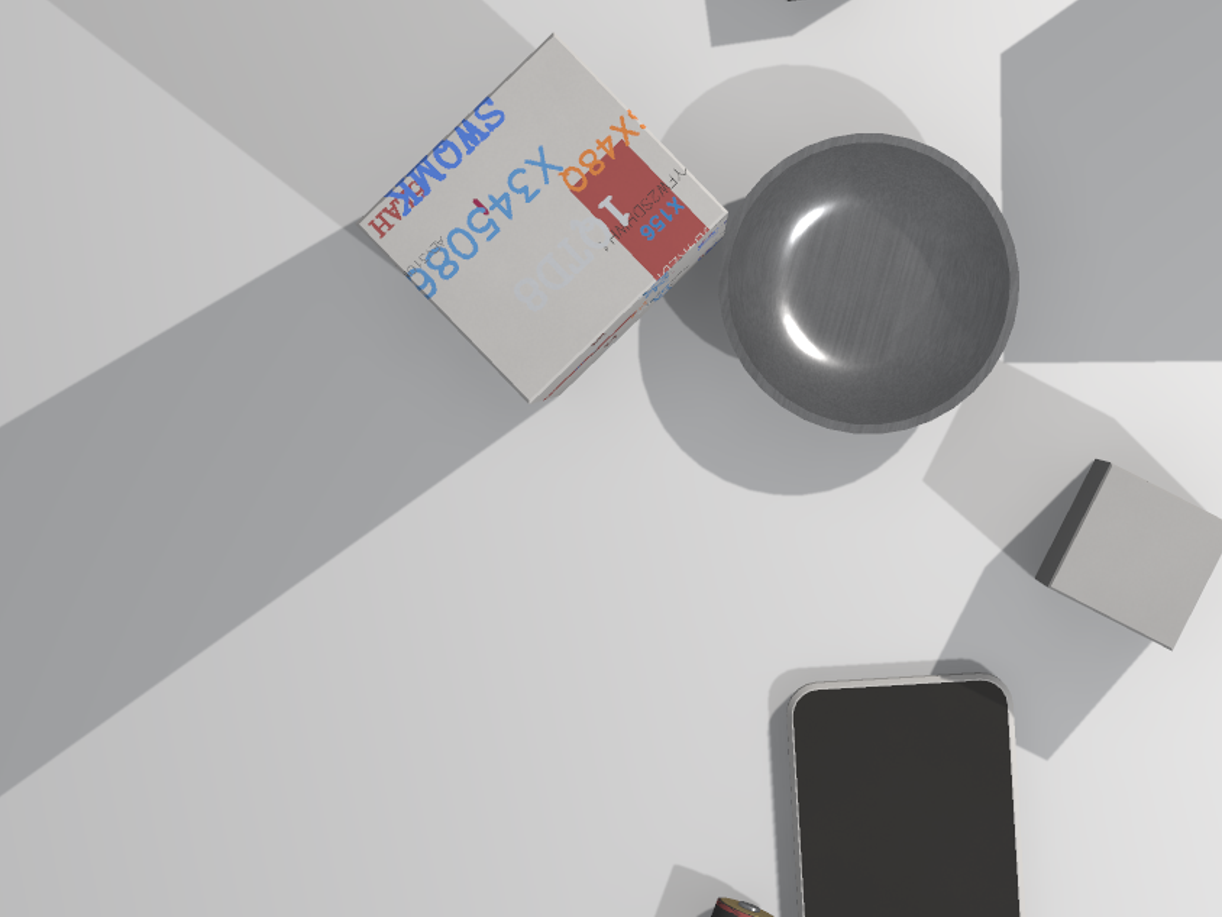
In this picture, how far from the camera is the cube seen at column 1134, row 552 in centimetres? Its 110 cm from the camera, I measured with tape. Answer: 110
